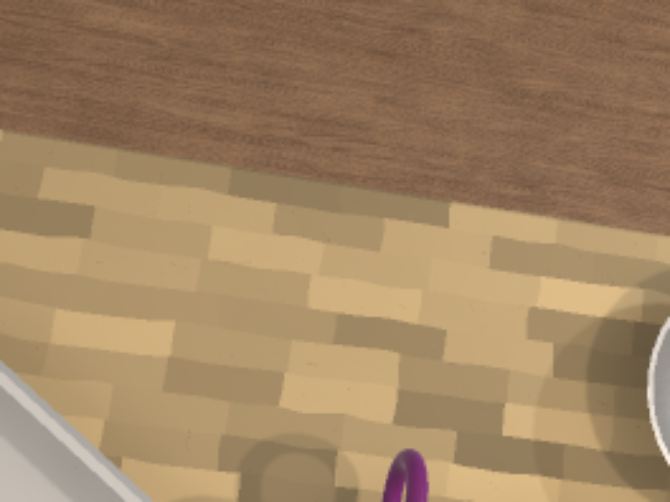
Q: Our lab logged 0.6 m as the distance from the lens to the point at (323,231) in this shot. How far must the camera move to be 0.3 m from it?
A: 0.3 m
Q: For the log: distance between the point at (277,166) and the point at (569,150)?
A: 0.483 m
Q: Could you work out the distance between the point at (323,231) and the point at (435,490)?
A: 0.172 m
